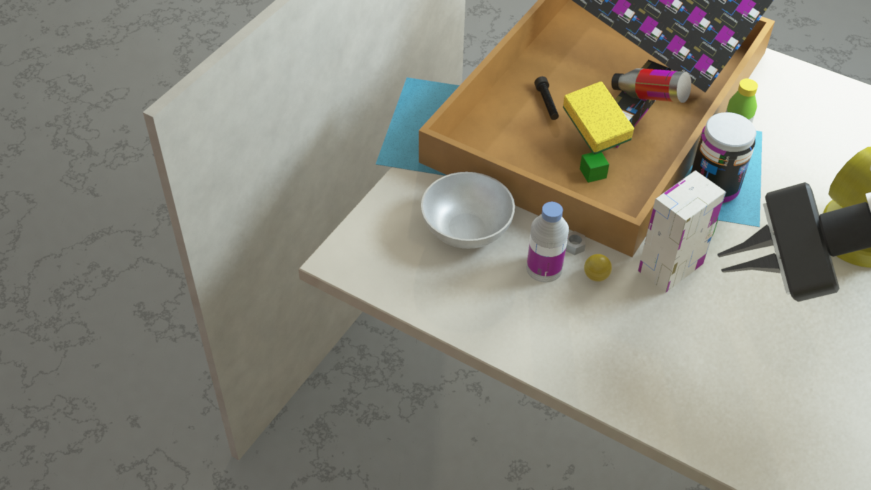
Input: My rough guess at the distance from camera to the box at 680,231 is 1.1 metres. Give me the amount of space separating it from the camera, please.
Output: ~1.56 metres
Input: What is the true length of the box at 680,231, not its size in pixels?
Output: ~0.19 metres
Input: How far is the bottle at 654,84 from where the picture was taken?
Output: ~1.84 metres
